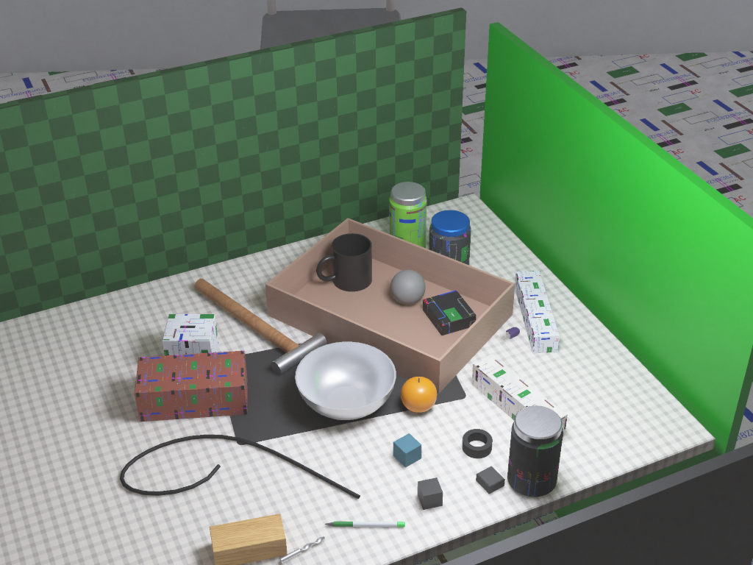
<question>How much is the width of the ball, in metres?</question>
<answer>Approximately 0.06 meters.</answer>
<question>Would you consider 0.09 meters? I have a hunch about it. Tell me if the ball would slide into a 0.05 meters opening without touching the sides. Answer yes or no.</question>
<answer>No.</answer>
